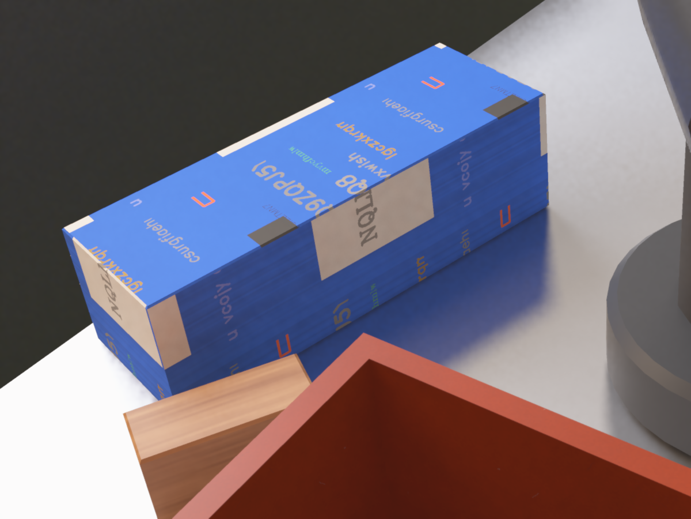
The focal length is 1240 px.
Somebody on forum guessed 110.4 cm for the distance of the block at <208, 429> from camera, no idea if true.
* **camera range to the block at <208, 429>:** 45 cm.
